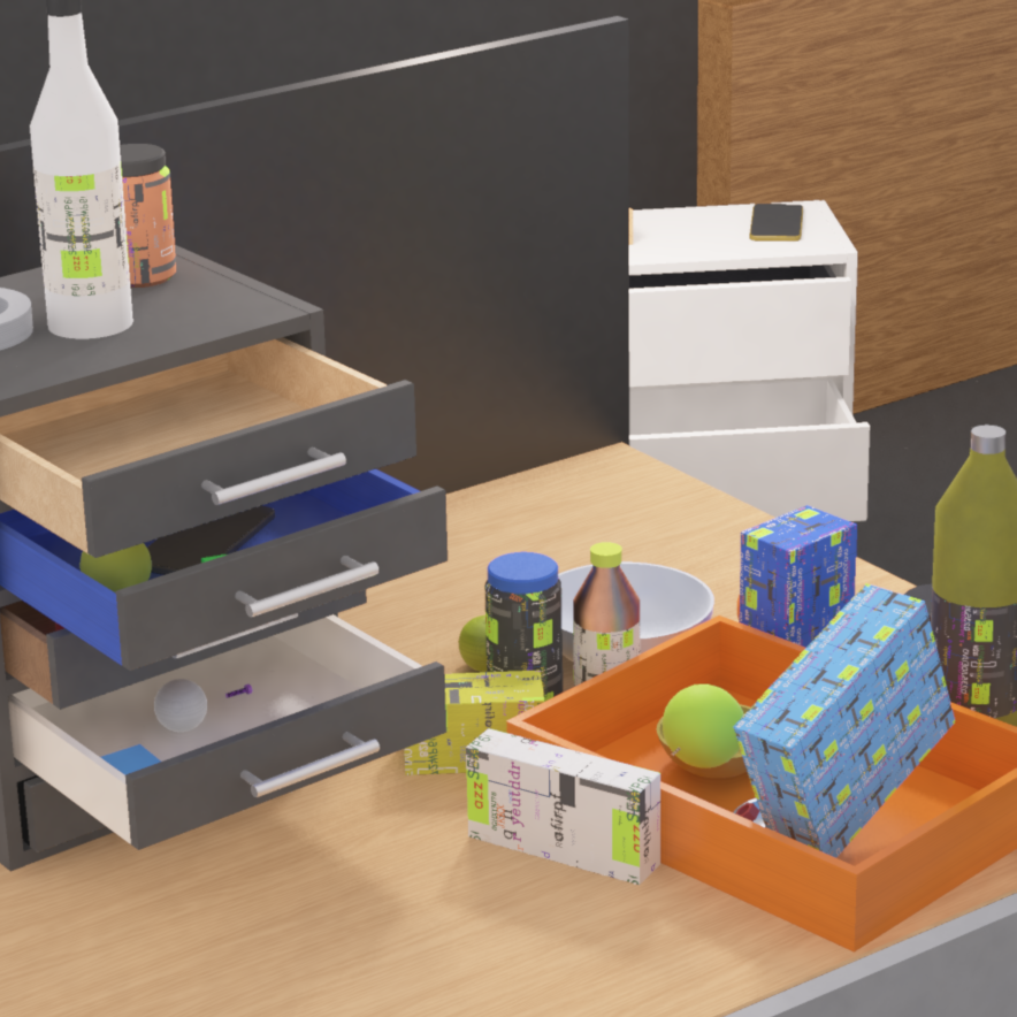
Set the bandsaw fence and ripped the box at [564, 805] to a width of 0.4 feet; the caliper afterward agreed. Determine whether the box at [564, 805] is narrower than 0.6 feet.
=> yes
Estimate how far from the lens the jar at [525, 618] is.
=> around 10.8 feet
